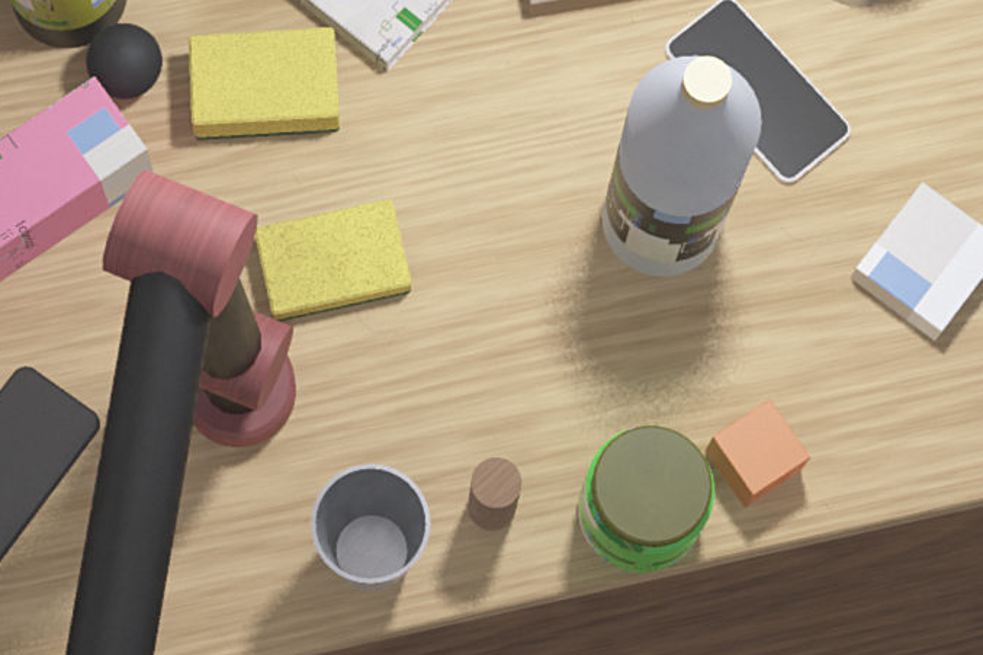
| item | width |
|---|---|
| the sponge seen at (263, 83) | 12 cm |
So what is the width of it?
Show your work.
Physical size = 12.0 cm (from the question)
No estimate is needed, so the answer is 12.0 cm.
